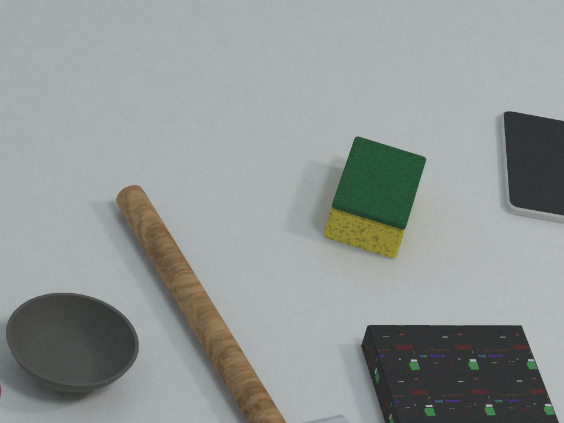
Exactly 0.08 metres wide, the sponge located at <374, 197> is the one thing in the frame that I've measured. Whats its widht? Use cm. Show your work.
Real size = 8.0 cm (your figure)
Answer: 8.0 cm
